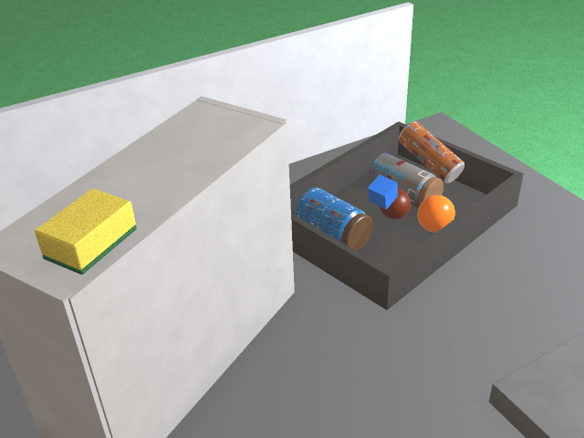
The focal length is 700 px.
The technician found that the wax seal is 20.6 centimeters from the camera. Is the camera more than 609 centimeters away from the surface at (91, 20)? No.
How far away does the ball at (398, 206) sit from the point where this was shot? Approximately 131.2 centimeters.
